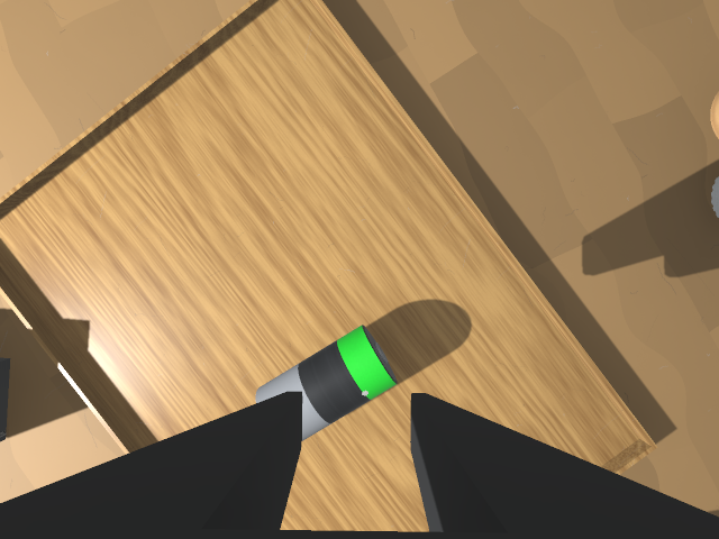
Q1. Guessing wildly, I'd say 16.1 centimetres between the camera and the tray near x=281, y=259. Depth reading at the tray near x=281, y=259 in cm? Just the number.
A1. 20.4

